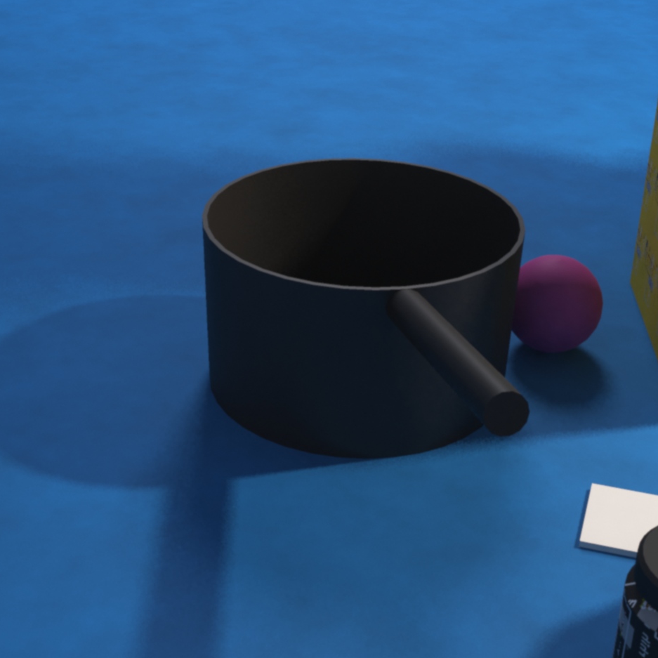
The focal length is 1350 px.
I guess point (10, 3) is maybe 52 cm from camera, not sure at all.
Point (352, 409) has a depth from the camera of 78.9 cm.
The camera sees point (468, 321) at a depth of 78.3 cm.
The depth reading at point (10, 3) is 166.3 cm.
